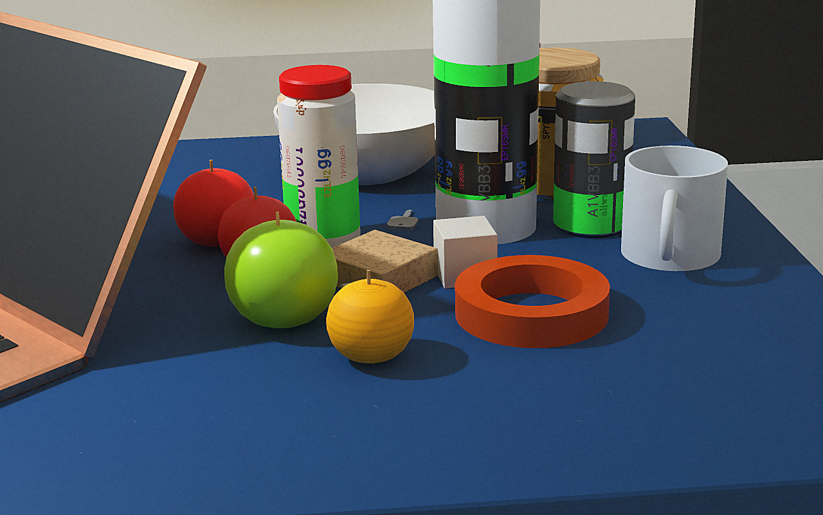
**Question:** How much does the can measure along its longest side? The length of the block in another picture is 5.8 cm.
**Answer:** 13.2 cm

